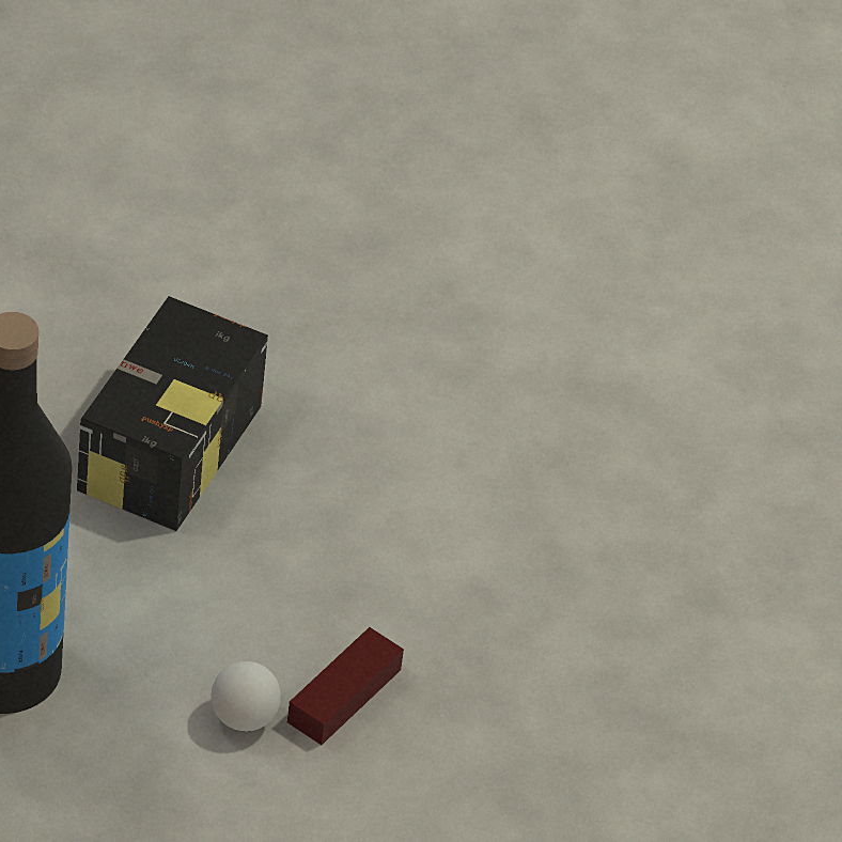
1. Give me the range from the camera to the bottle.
About 273 cm.
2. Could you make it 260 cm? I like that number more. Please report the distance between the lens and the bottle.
About 273 cm.
